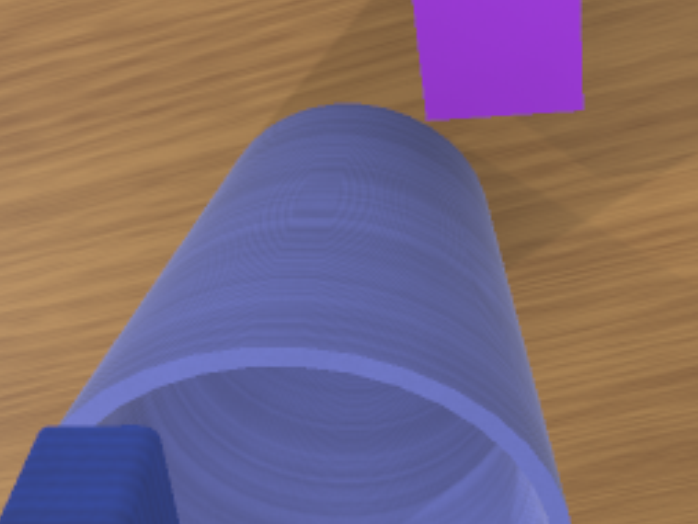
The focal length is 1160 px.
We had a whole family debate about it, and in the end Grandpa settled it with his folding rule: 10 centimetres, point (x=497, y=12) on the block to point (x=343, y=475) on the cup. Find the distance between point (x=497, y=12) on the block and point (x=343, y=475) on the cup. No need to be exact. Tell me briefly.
Straight line: 10 centimetres.

